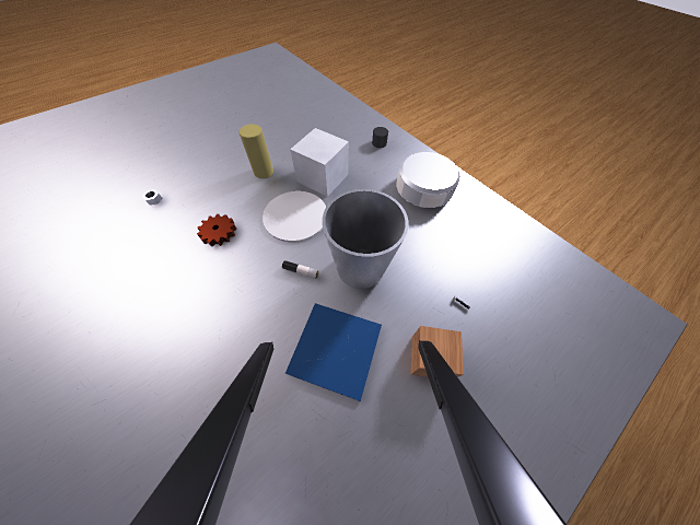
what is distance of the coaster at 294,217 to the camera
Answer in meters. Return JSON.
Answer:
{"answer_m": 0.369}
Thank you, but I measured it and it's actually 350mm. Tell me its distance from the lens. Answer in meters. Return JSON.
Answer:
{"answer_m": 0.35}
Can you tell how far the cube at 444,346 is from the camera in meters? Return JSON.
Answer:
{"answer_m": 0.236}
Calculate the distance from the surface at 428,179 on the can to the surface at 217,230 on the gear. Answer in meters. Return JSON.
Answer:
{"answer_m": 0.273}
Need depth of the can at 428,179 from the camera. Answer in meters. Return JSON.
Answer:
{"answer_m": 0.347}
